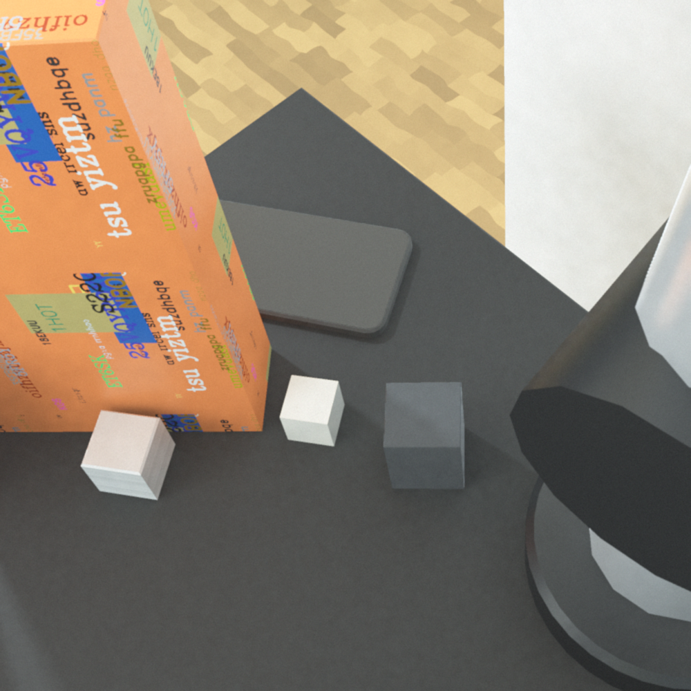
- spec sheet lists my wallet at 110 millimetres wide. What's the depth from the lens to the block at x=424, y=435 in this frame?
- I'd estimate 537 millimetres.
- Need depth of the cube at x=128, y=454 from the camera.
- It's 571 millimetres away.
